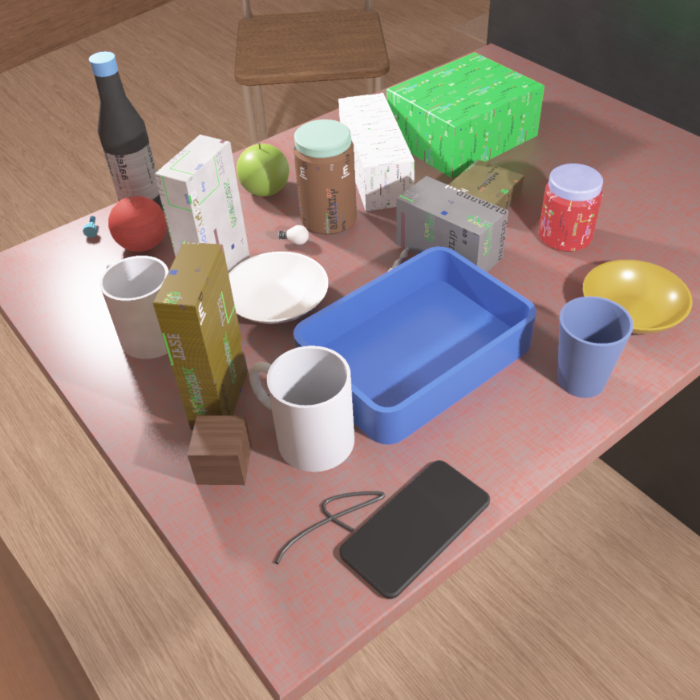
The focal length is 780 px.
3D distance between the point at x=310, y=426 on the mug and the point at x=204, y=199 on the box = 30.8 centimetres.
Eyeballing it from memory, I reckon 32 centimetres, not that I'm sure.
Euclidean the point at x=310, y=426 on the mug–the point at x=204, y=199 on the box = 30.8 centimetres.
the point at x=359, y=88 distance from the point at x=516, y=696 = 233.1 centimetres.
